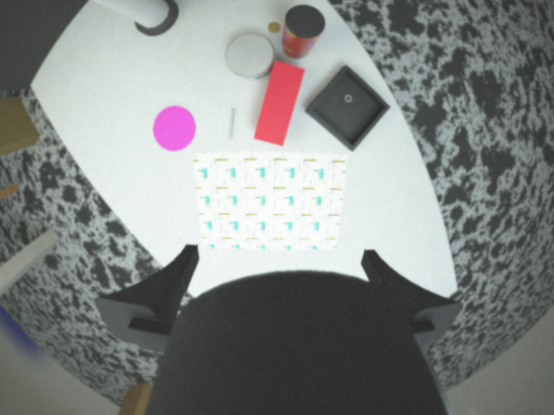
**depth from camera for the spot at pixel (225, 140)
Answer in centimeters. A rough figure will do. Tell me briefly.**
Depth: 43 cm.

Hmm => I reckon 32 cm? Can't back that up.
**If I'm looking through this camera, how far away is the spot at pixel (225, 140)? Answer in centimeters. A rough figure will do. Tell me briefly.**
Estimated at 43 cm.

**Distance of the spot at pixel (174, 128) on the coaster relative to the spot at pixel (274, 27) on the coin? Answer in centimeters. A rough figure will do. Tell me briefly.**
My estimate is 27 cm.

